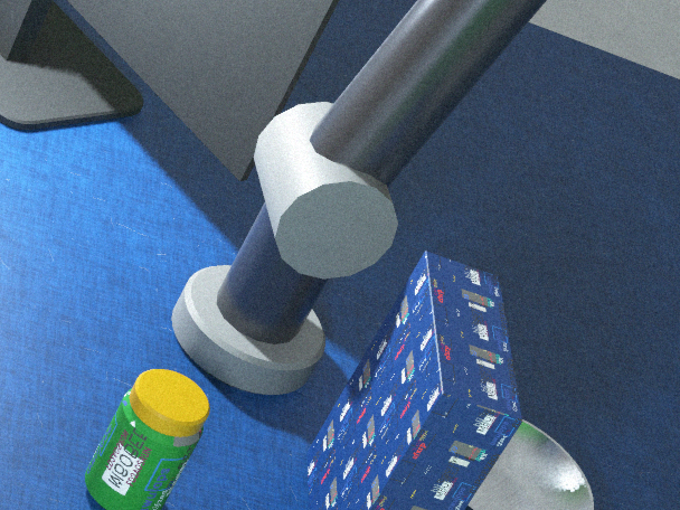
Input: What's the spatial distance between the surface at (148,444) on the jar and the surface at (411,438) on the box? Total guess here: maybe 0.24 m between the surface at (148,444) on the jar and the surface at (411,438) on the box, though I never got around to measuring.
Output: Approximately 0.18 m
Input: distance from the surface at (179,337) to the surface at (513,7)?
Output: Approximately 0.39 m
